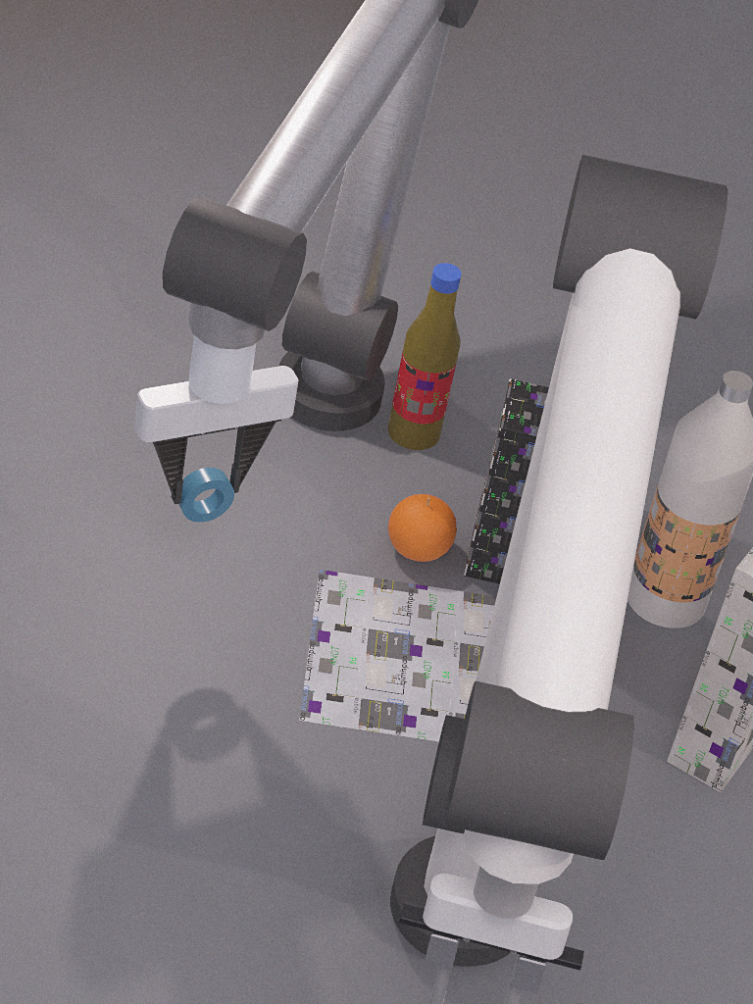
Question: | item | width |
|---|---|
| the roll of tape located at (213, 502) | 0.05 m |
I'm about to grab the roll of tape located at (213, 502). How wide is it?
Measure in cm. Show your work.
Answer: True size ≈ 5.0 cm (your figure)
So the width is 5.0 cm.
